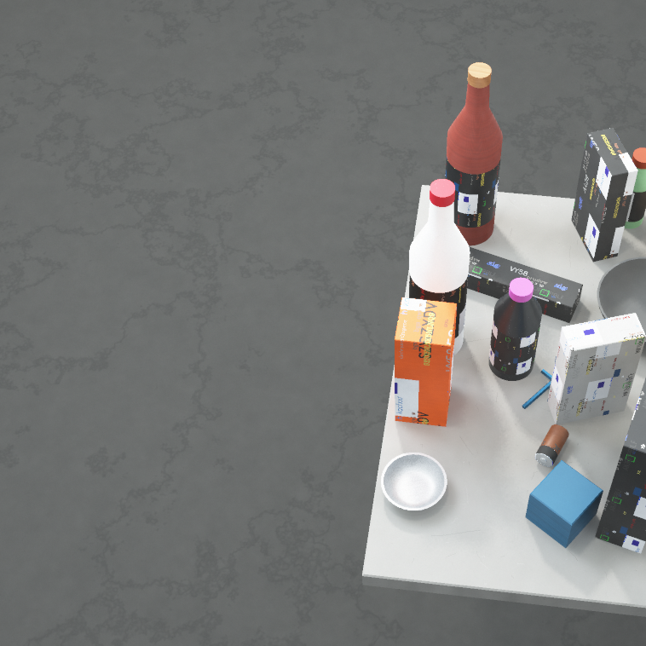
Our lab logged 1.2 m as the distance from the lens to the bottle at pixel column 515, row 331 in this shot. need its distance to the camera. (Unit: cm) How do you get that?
Distance ≈ 120.0 cm (from the question)
No estimate is needed, so the answer is 120.0 cm.
